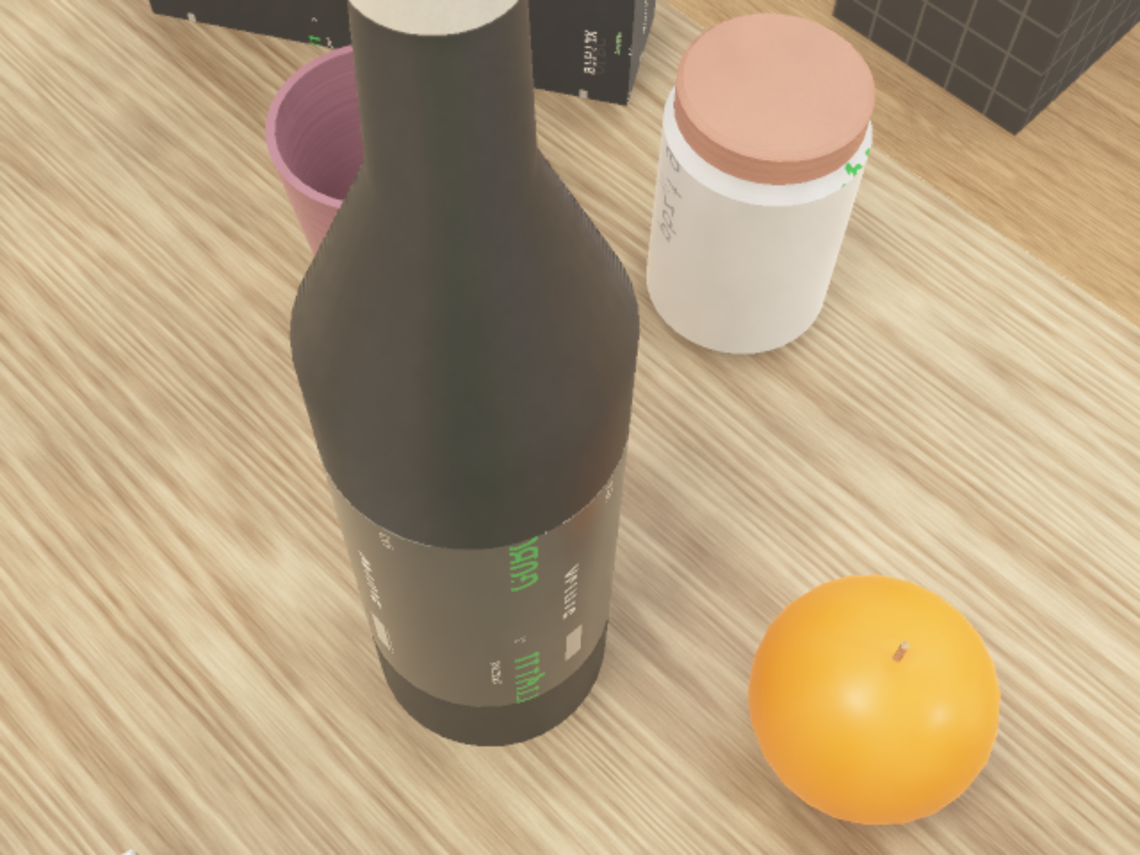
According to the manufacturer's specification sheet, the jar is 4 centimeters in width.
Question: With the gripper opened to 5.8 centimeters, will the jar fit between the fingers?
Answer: Yes

